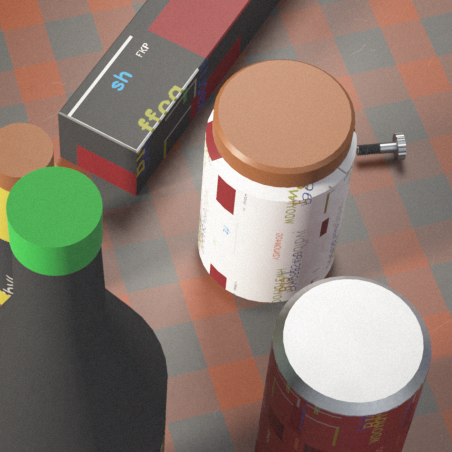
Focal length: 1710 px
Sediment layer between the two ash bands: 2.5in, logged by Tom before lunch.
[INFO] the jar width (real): 3in
